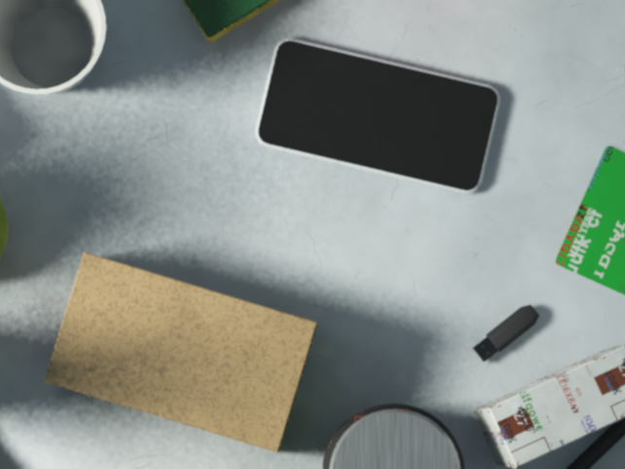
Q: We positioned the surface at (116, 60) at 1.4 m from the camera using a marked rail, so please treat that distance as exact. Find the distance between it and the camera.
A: 1.4 m.
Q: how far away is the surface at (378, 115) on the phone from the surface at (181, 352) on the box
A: Approximately 0.15 m.
